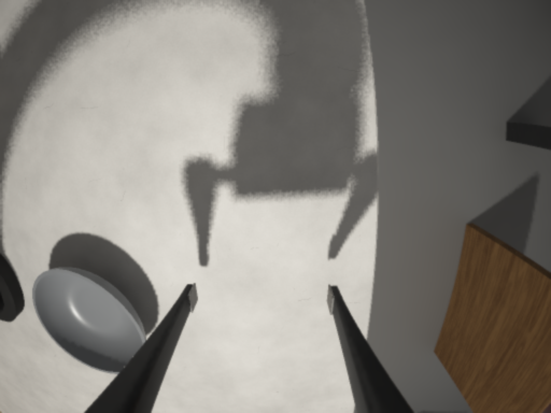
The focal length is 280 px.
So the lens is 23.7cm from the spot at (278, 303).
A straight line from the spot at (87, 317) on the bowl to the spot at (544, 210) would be 245.1cm long.
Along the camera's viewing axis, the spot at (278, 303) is 23.7cm out.
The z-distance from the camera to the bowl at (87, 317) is 22.8cm.
